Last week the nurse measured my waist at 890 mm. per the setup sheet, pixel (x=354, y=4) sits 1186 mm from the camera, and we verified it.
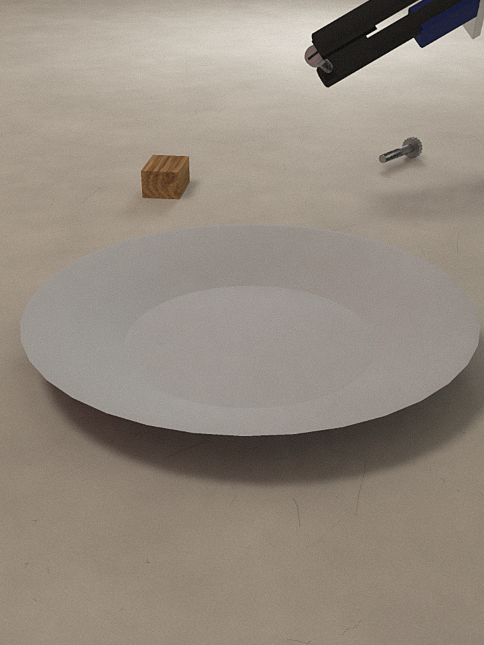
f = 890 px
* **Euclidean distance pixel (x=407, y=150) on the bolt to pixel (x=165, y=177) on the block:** 165 mm
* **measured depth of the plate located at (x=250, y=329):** 363 mm
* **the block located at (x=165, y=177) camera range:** 507 mm
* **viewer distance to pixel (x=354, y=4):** 1186 mm
